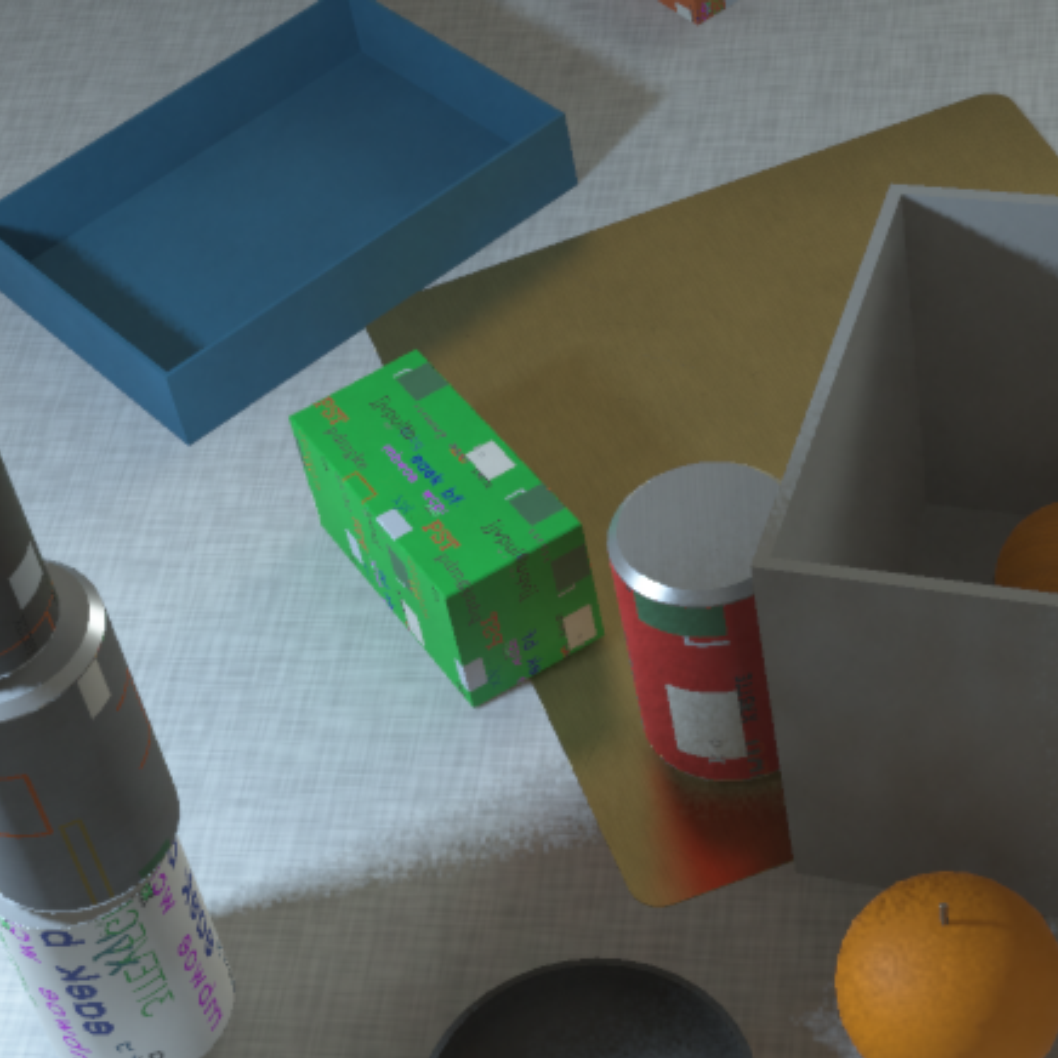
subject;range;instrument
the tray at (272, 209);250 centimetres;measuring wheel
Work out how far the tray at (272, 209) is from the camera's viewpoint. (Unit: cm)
250

